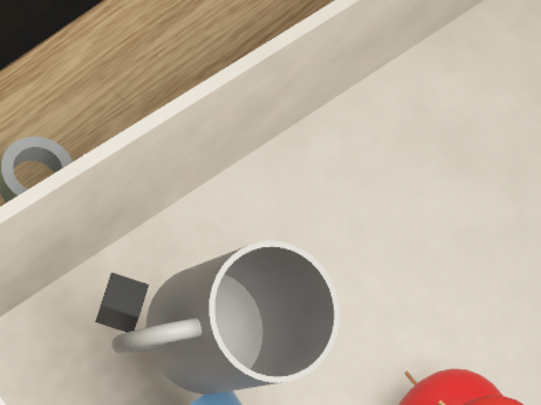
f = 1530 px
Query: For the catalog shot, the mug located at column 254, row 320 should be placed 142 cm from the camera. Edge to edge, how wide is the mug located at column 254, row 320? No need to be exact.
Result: roughly 7 cm
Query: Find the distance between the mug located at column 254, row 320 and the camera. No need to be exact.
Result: roughly 89 cm
